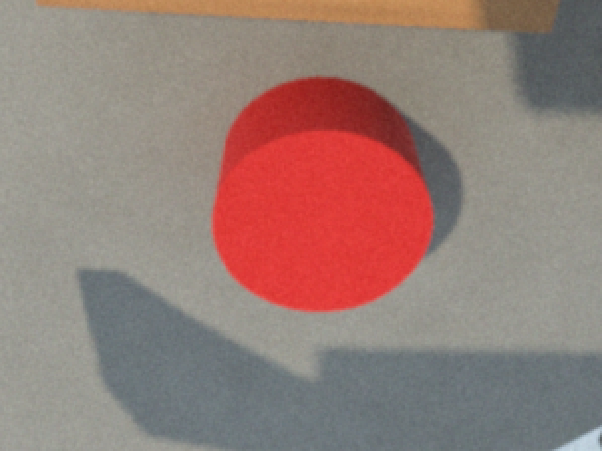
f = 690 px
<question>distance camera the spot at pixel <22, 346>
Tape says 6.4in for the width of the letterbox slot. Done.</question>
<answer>6.4in</answer>
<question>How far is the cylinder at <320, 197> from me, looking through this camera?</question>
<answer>4.5in</answer>
